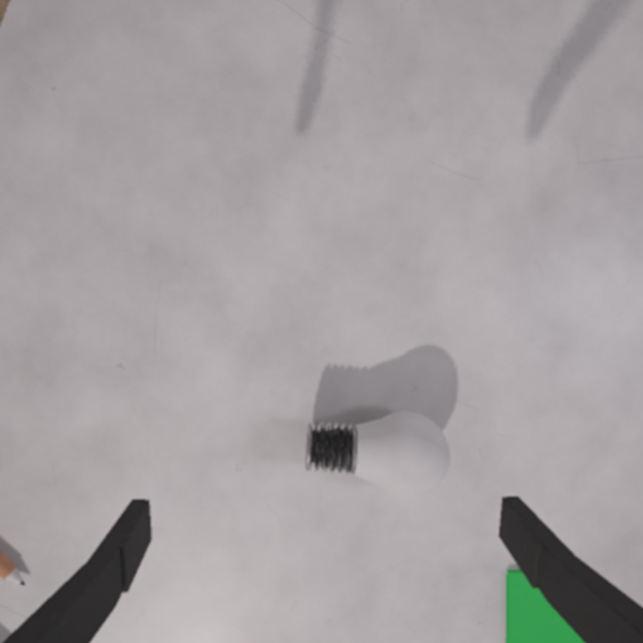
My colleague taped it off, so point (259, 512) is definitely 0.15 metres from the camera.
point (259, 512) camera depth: 0.15 metres
